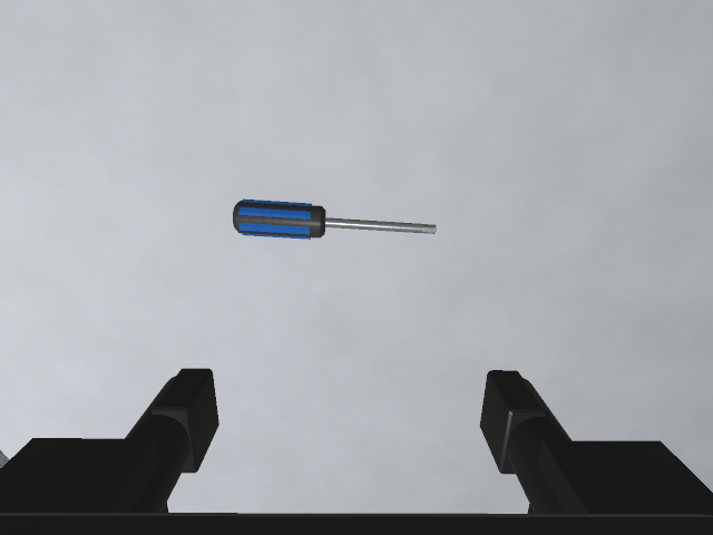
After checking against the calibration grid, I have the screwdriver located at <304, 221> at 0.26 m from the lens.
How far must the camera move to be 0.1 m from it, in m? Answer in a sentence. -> It works out to 0.16 m.
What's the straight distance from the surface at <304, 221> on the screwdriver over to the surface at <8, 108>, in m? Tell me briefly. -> 0.204 m
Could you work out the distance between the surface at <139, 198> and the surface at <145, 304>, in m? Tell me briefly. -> Straight line: 0.083 m.
